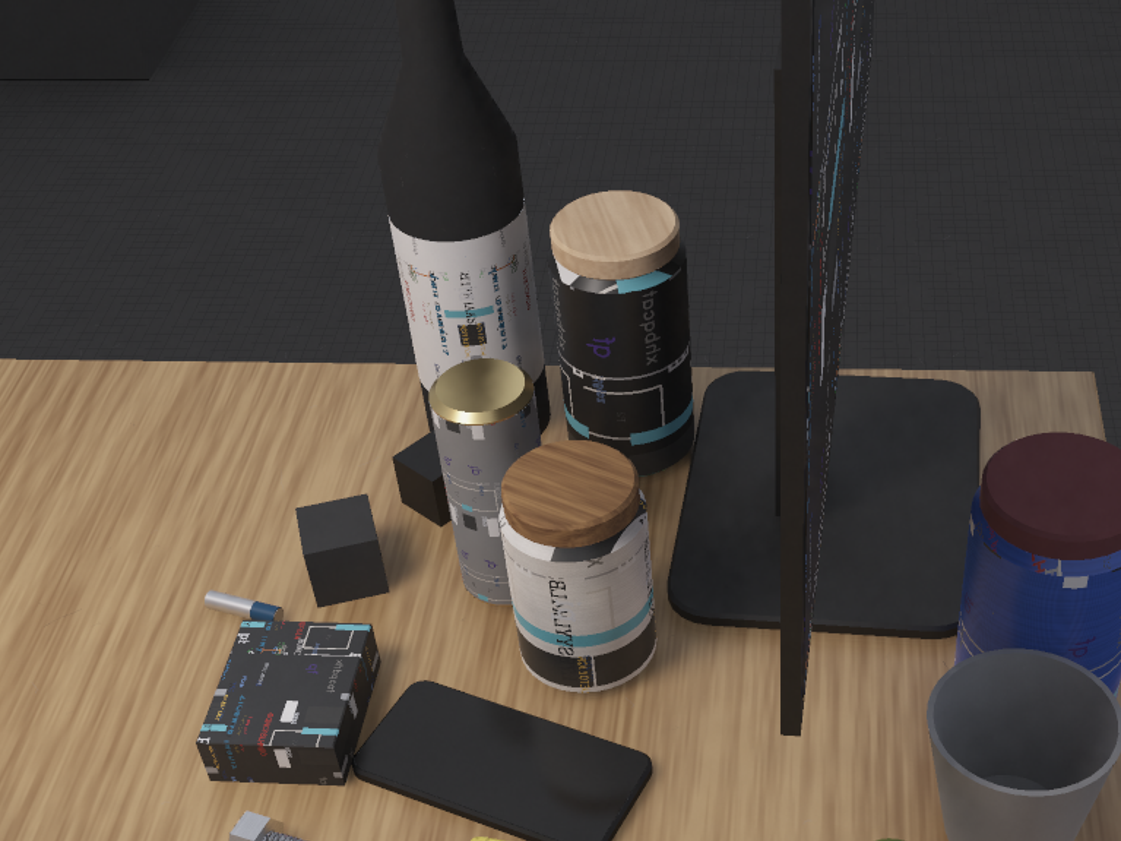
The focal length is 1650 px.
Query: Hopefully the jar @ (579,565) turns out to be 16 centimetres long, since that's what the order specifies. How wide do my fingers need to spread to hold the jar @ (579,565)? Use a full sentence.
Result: Measured across, the jar @ (579,565) comes to 6.9 centimetres.
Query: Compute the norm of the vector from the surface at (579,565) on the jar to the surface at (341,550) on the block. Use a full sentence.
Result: The surface at (579,565) on the jar and the surface at (341,550) on the block are 16.9 centimetres apart.
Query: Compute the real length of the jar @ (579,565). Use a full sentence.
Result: The longest visible dimension of the jar @ (579,565) is 12.9 centimetres.
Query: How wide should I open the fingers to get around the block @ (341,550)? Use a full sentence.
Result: The block @ (341,550) has a width of 4 centimetres.
